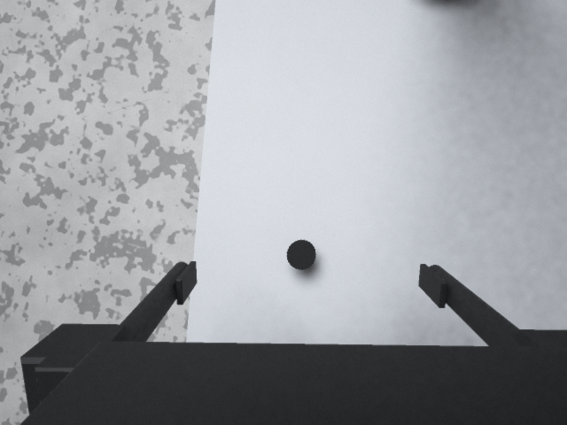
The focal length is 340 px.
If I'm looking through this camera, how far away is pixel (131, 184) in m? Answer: about 0.256m
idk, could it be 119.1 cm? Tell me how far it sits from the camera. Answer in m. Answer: about 0.256m
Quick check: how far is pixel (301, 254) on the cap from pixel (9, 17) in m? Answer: about 0.296m
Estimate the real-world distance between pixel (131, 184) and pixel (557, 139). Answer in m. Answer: about 0.3m
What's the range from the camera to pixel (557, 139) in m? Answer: about 0.231m
